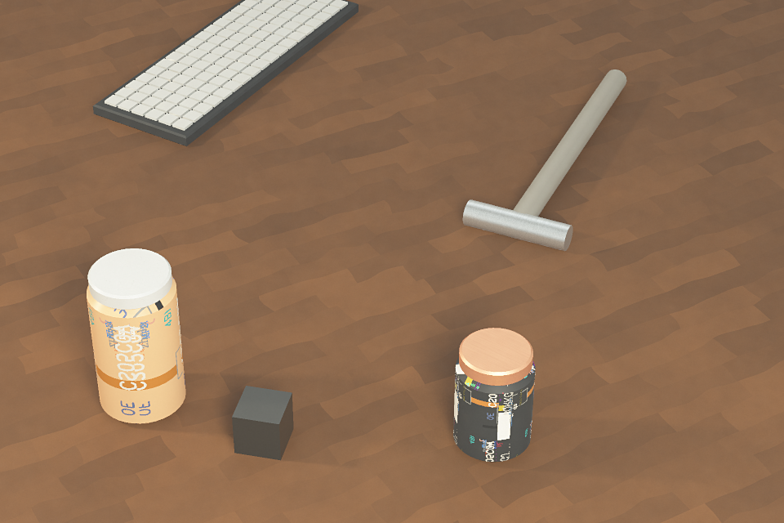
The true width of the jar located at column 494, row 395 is 0.07 m.
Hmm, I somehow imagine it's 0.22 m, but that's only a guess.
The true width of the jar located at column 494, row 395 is 0.07 m.
